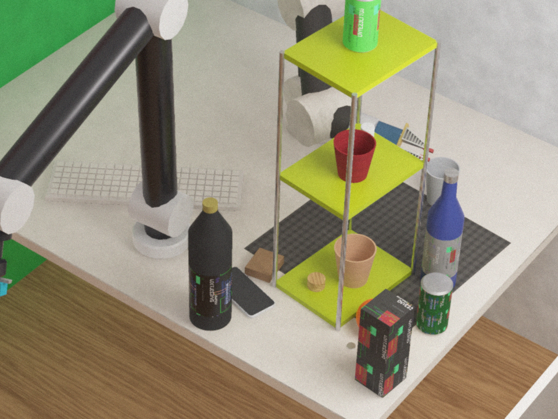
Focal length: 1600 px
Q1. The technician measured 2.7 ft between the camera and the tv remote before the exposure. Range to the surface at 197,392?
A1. The depth of the surface at 197,392 is 13.2 ft.

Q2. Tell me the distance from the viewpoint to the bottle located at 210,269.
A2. The range from the camera to the bottle located at 210,269 is 10.4 ft.

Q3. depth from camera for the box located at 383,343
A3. The camera sees the box located at 383,343 at a depth of 10 ft.

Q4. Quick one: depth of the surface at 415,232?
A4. The camera sees the surface at 415,232 at a depth of 11 ft.

